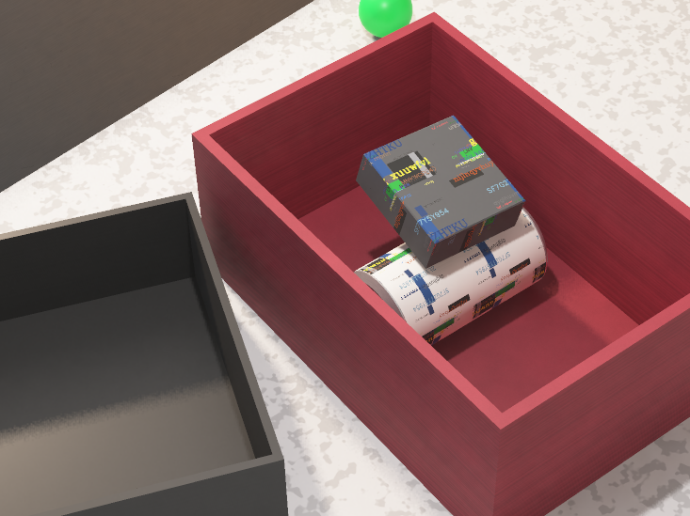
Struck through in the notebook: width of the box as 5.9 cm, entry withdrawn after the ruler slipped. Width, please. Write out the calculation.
Depth ≈ 103.0 cm
Endpoints: (392, 226), (485, 154)
Span in the image = √((485 − 392)² + (226 − 154)²) = 118 px
Focal length ≈ 1620 px
Real span = depth × span in the image ÷ focal length = 103.0 × 118 ÷ 1620 = 7.5 cm
